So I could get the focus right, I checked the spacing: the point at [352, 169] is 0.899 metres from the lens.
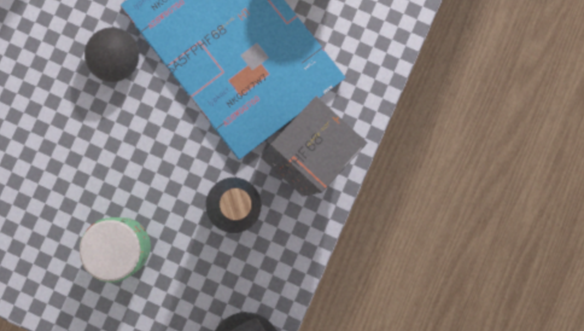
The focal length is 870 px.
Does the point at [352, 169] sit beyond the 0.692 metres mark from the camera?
yes
